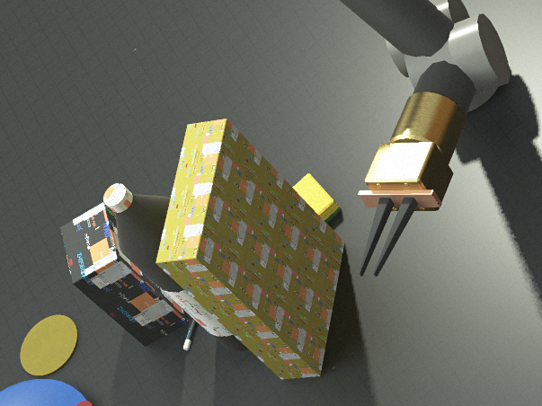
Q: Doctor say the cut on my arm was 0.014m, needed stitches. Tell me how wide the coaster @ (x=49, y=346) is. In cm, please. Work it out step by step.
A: Depth ≈ 303.7 cm
Endpoints: (25, 370), (73, 322)
Size in the image = √((73 − 25)² + (370 − 322)²) = 68 px
Focal length ≈ 2320 px
True size = depth × size in the image / focal length = 303.7 × 68 / 2320 = 8.9 cm
